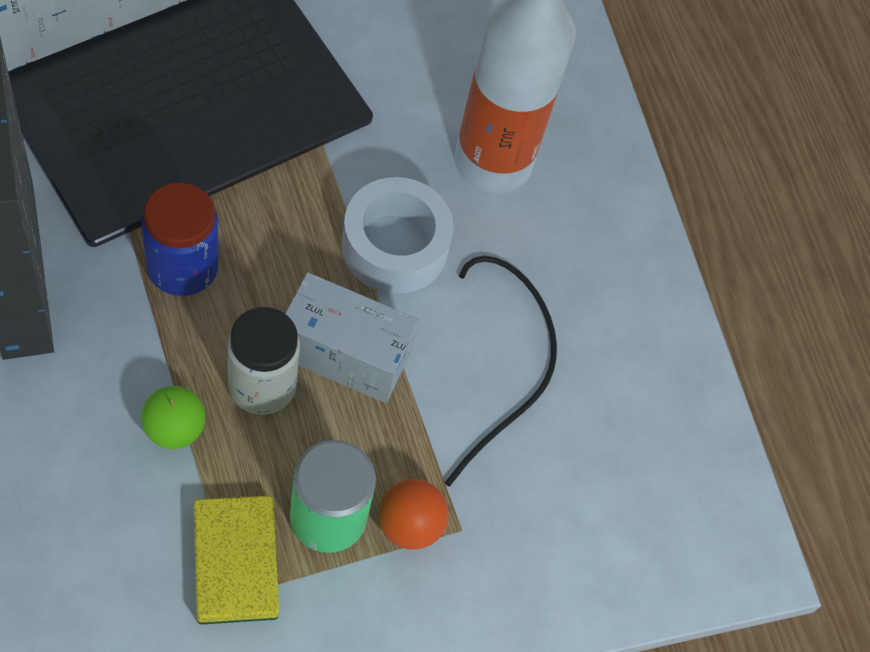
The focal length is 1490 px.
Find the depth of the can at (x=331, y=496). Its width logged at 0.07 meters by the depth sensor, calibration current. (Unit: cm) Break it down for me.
Actual span = 7.0 cm, as given
Edges: (292, 491), (371, 501)
Apparent span = √((371 - 292)² + (501 - 491)²) = 80 px
Depth = focal length × actual span / apparent span = 1490 × 7.0 / 80 = 130.4 cm
